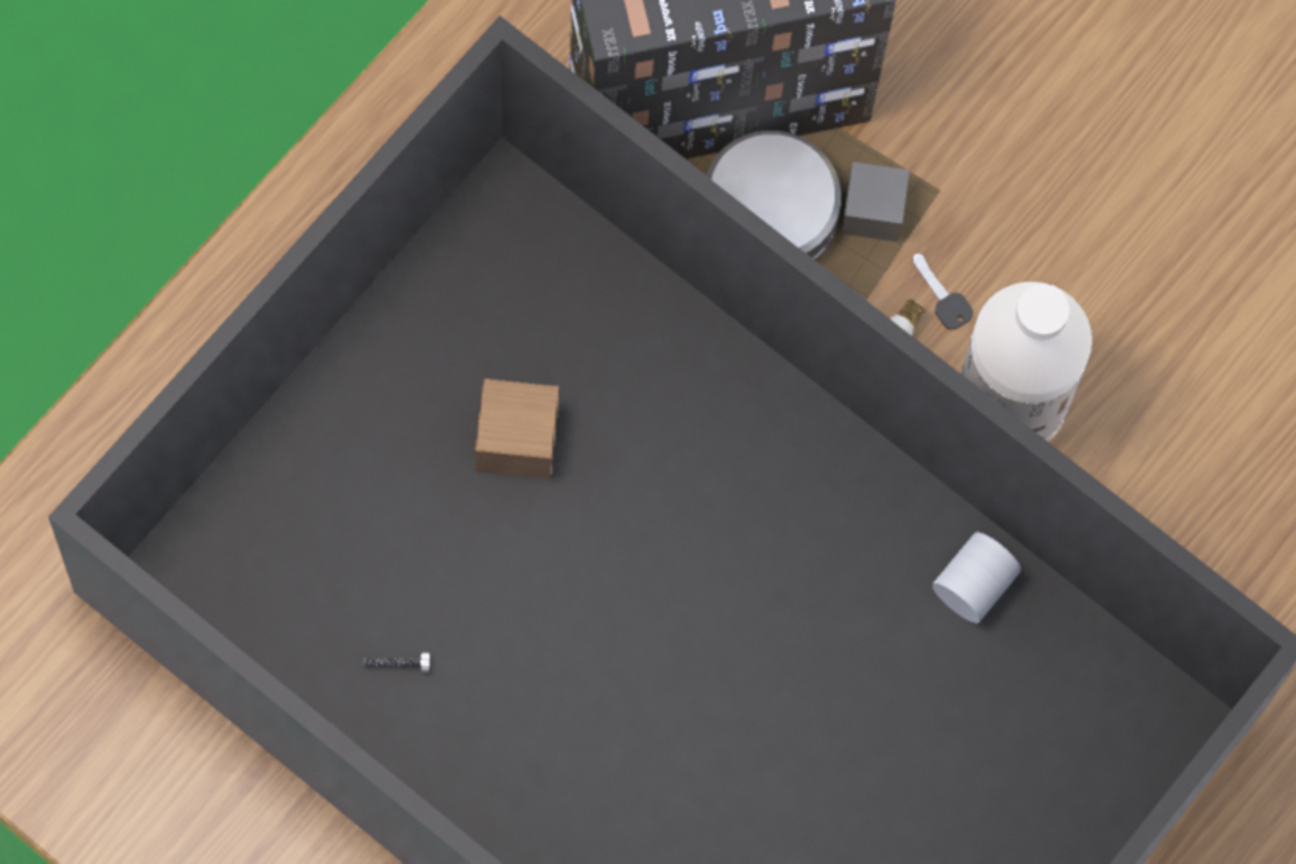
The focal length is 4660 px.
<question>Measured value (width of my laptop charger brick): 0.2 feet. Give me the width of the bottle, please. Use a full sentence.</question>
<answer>The width across the bottle works out to 0.2 feet.</answer>
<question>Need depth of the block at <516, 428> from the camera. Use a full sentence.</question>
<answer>The block at <516, 428> sits 9.2 feet from the camera.</answer>
